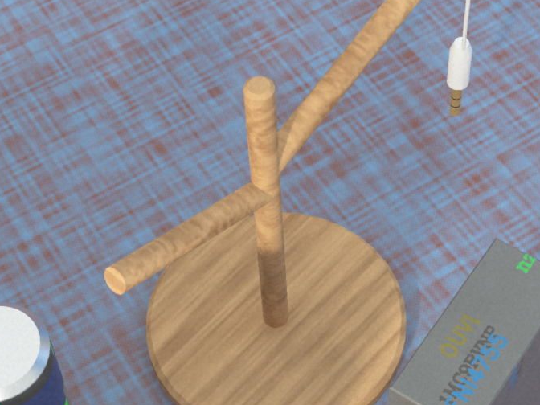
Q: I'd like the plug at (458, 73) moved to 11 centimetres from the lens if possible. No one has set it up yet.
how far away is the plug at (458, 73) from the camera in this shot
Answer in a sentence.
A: It's 83 centimetres away.
